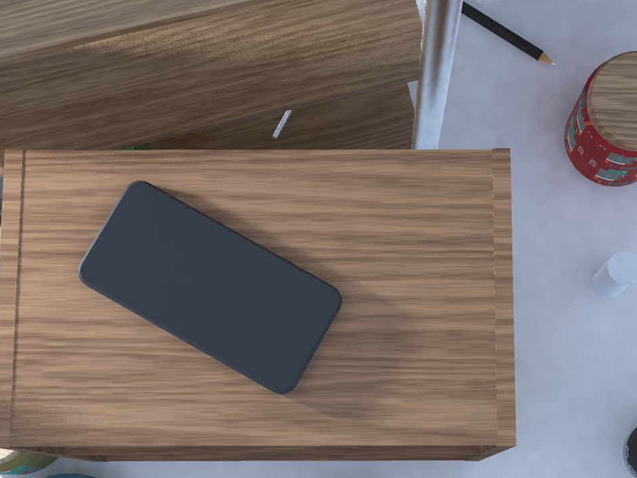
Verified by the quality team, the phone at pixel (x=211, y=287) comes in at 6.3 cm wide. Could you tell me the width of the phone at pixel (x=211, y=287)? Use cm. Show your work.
Physical size = 6.3 cm (from the question)
So the width is 6.3 cm.
